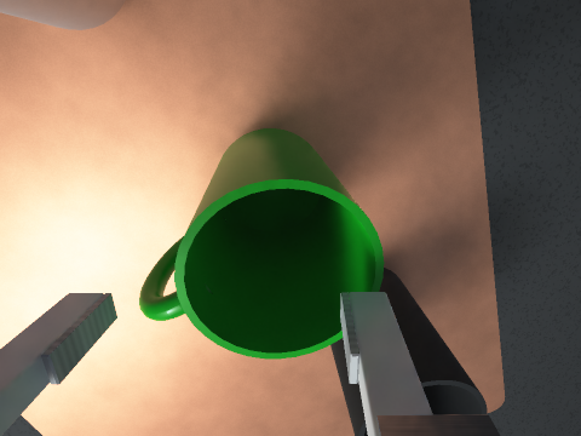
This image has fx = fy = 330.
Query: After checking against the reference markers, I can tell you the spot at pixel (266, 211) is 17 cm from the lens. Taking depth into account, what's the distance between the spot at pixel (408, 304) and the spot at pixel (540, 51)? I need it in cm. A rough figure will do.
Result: I get 14 cm.
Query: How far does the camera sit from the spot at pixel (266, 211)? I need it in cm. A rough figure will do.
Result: 17 cm.
